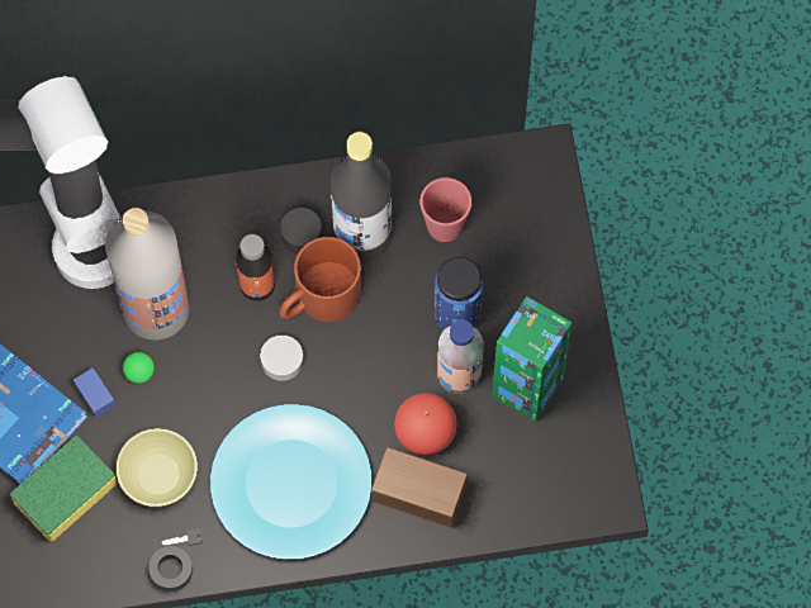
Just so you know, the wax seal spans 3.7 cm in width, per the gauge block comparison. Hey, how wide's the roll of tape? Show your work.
Distance ≈ 369.9 cm
Endpoints: (148, 568), (191, 568)
Size in pixels = 191 - 148 = 43 px
Focal length ≈ 2940 px
Real size = distance × size in pixels / focal length = 369.9 × 43 / 2940 = 5.4 cm
